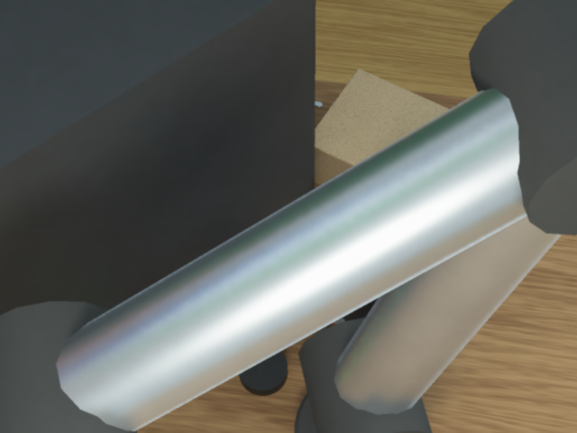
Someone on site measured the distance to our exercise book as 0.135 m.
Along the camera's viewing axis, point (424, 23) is 2.176 m out.
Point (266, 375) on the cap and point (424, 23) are 1.375 m apart.
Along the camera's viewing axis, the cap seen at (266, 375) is 0.984 m out.
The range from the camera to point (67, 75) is 0.757 m.
